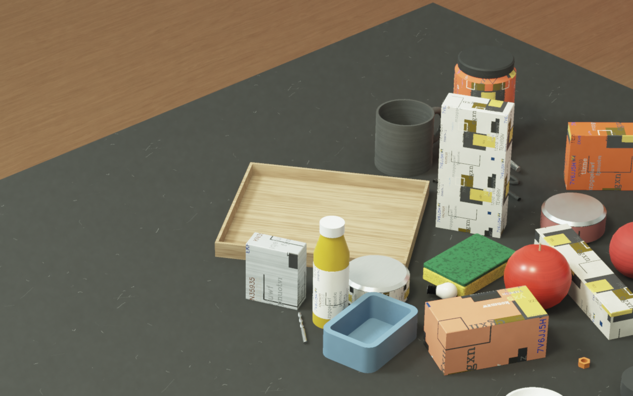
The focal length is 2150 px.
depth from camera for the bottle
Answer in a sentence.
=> I'd say 2.57 m.
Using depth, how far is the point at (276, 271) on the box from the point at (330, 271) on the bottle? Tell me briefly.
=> Roughly 0.09 m in a straight line.
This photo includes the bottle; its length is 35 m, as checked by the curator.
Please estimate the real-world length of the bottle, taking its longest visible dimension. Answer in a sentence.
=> That 35 m doesn't fit this picture. I'd estimate 0.13 m.
